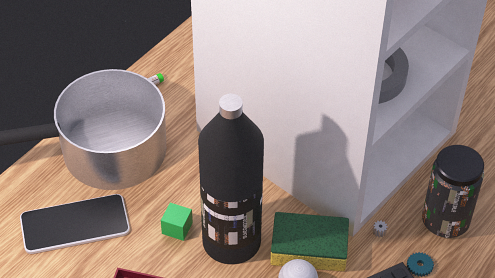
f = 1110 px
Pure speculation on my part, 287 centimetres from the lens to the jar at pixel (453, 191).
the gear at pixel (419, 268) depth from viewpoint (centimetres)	162
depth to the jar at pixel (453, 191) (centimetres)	157
